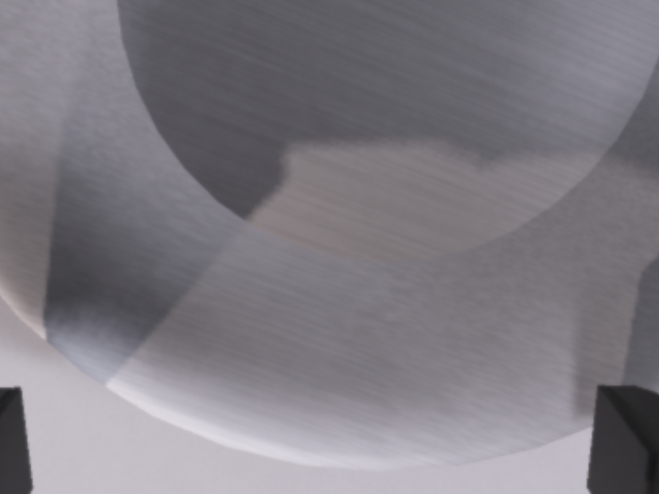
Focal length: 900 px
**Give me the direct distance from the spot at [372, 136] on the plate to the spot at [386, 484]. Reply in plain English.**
6.7 centimeters or so.

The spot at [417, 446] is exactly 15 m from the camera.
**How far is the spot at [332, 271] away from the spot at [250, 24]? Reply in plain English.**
4.2 centimeters or so.

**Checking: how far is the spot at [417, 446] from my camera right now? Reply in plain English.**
15 m can't be right. It looks like about 15 centimeters.

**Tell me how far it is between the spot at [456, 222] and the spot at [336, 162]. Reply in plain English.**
Looks like 2.3 centimeters.

